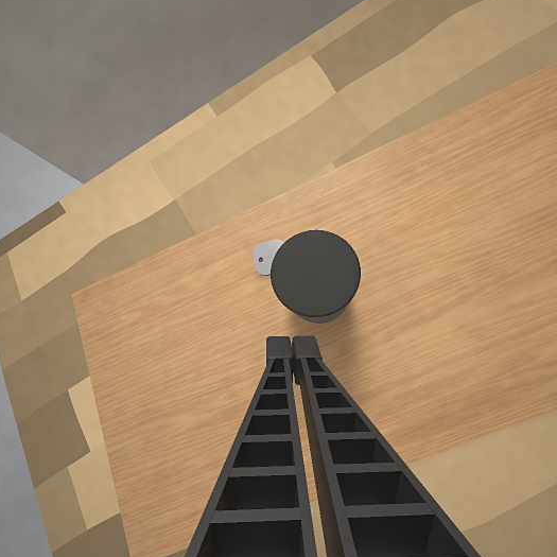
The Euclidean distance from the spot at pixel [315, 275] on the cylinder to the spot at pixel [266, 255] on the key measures 8.8 centimeters.
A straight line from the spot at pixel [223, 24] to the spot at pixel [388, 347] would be 59.9 centimeters long.
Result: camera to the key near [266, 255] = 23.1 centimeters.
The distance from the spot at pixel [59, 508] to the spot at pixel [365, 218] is 33.7 centimeters.
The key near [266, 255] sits 23.1 centimeters from the camera.
